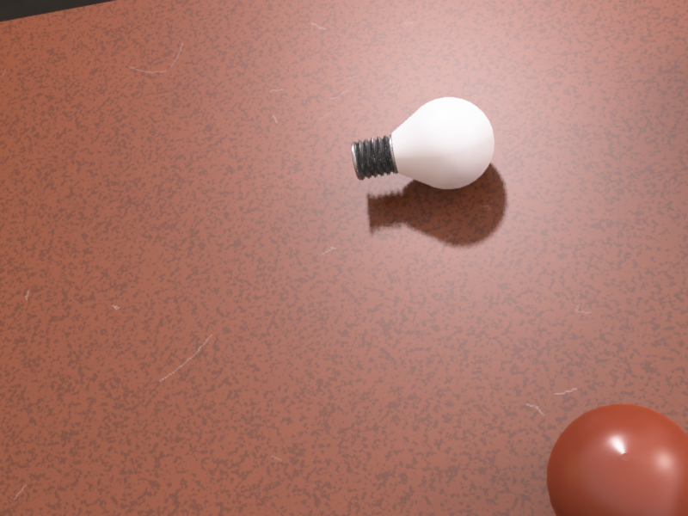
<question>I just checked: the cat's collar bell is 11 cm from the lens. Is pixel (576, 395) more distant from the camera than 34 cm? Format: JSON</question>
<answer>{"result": false}</answer>
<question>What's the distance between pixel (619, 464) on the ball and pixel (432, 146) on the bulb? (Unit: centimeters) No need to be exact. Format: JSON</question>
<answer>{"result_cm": 12}</answer>
